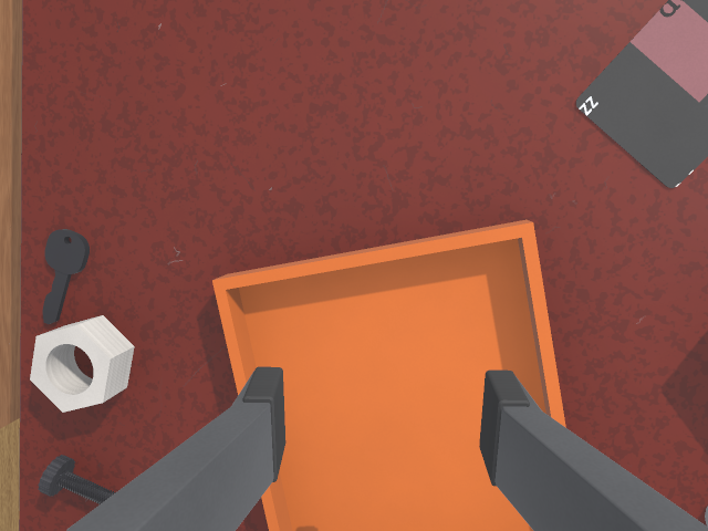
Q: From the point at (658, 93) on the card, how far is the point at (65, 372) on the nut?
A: 295 millimeters.
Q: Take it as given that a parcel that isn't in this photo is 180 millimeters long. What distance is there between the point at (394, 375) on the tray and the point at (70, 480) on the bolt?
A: 173 millimeters.
